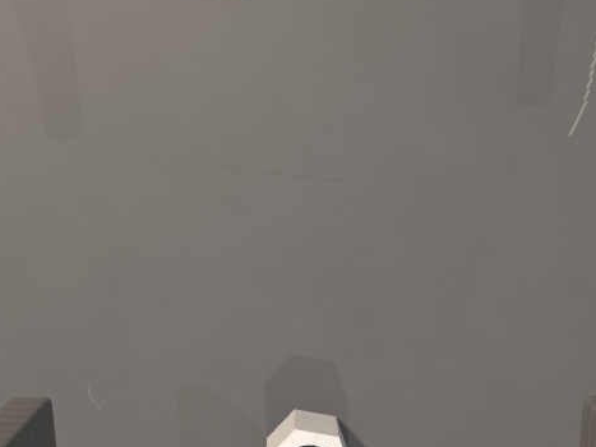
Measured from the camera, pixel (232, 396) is 154 millimetres away.
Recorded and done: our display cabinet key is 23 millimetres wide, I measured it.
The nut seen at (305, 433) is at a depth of 145 millimetres.
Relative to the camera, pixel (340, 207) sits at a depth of 145 millimetres.
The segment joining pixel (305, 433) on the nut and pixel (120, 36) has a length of 105 millimetres.
